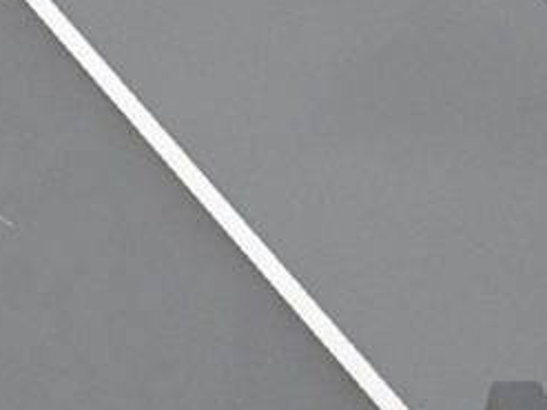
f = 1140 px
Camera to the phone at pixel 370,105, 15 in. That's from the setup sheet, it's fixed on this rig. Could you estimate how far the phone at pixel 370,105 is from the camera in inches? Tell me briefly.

Depth: 15 in.

